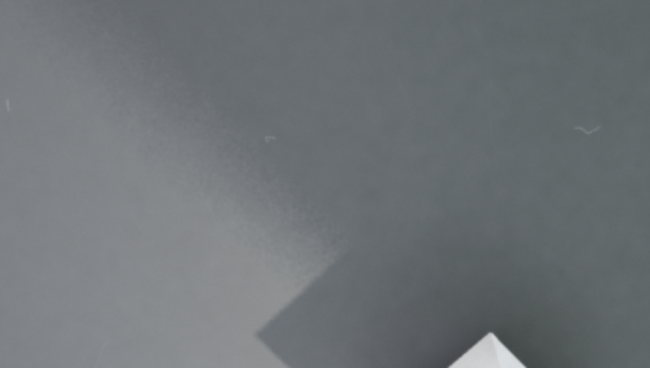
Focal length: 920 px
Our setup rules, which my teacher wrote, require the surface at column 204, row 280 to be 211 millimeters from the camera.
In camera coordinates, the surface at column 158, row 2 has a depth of 229 millimeters.
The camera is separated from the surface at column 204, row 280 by 247 millimeters.
